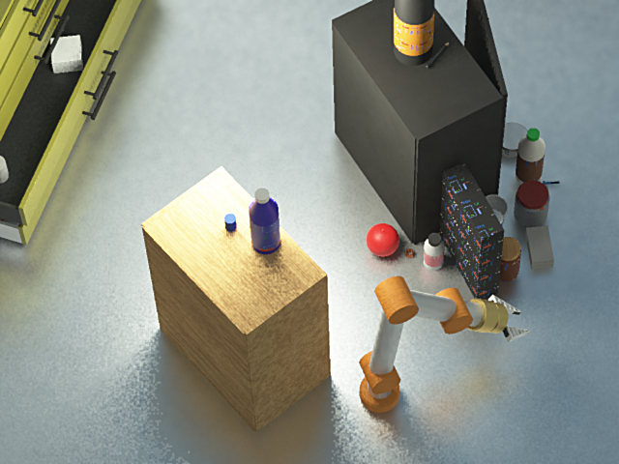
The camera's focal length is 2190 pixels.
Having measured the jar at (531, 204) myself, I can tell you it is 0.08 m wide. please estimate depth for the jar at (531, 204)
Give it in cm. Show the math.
Actual span = 8.0 cm (as stated)
Edges: (514, 201), (548, 205)
Span in pixels = √((548 - 514)² + (205 - 201)²) = 34 px
Distance from the camera = focal length · actual span / span in pixels = 2190 · 8.0 / 34 = 515.3 cm
